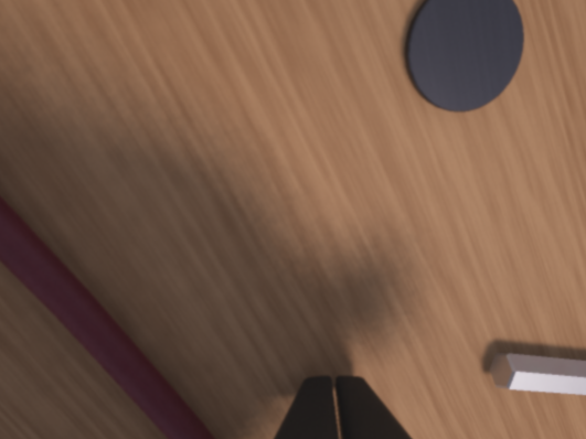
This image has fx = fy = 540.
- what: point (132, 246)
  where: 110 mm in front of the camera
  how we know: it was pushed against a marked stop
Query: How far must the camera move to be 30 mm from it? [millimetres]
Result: 80
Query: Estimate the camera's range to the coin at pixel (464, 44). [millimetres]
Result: 111
